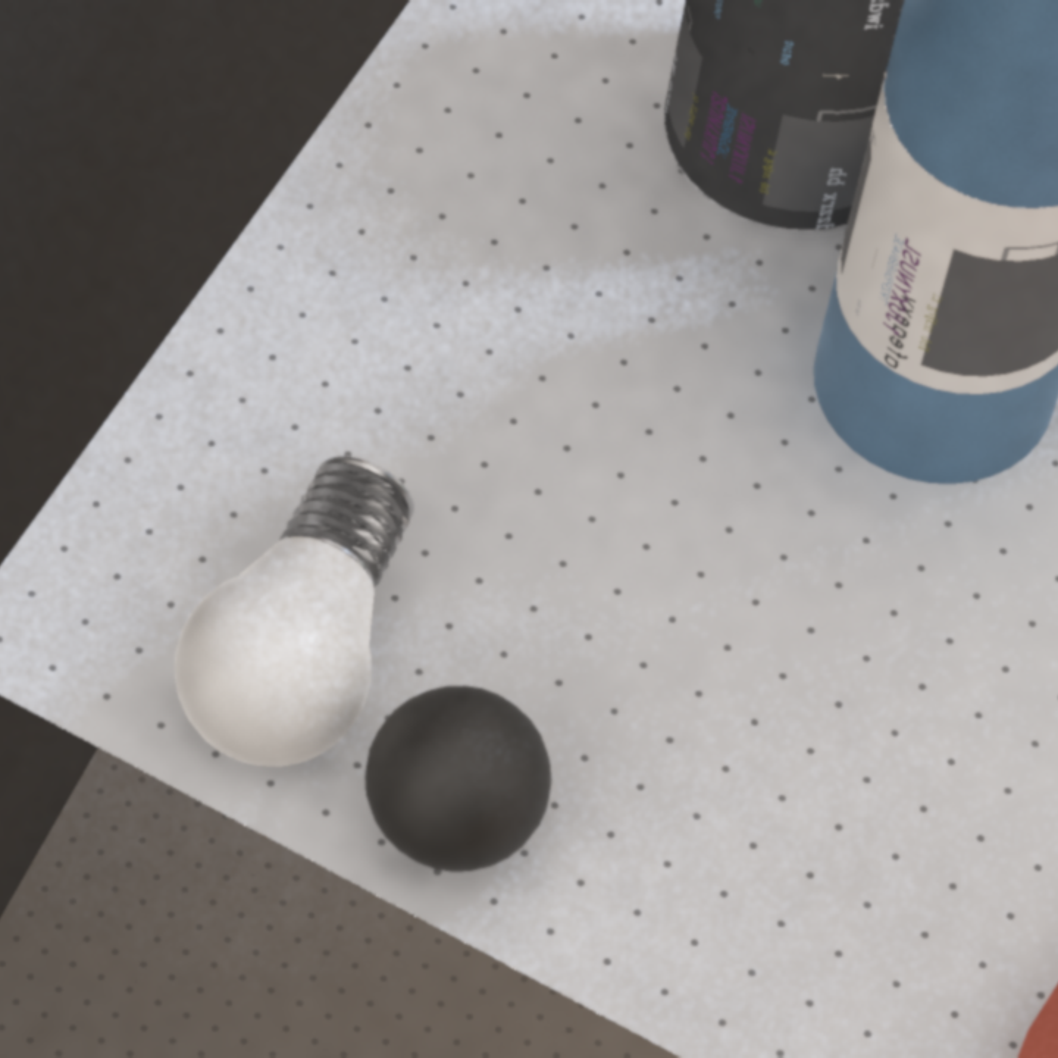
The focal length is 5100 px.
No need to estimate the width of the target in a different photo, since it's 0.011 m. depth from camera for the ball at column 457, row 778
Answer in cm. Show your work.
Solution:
Physical span ≈ 4.2 cm
Edge pixels: (365, 778), (551, 778)
Span in the image = 551 - 365 = 186 px
Distance from the camera = focal length × physical span / span in the image = 5100 × 4.2 / 186 = 115.2 cm
